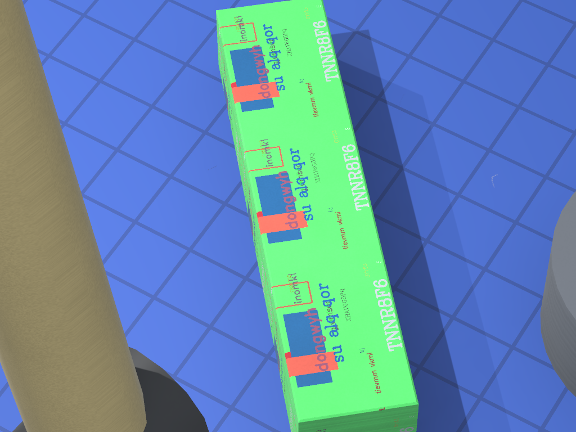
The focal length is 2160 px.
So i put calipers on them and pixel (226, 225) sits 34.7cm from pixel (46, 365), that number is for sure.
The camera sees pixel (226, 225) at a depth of 121.7cm.
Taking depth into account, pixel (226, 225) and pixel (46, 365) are 34.7cm apart.
